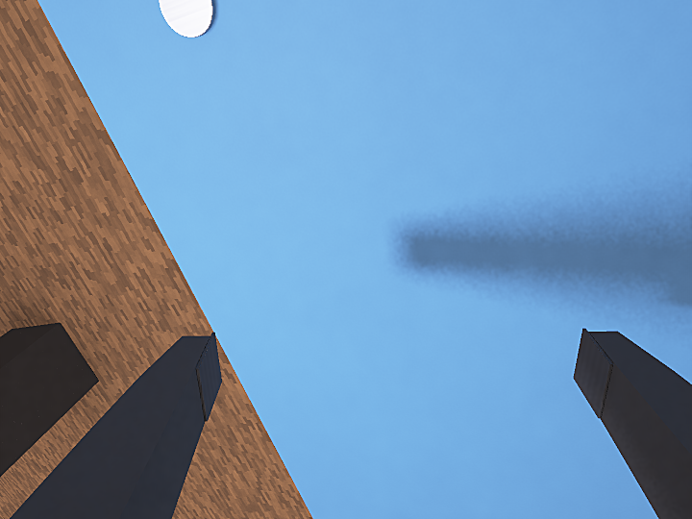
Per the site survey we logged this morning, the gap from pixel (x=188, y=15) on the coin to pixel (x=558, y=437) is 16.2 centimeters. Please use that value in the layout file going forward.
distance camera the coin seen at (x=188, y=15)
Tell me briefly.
13.3 centimeters.
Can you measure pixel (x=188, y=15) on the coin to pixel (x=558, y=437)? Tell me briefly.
16.2 centimeters
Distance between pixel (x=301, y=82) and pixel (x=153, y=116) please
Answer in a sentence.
I get 4.9 centimeters.
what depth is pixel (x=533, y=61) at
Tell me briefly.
11.4 centimeters.
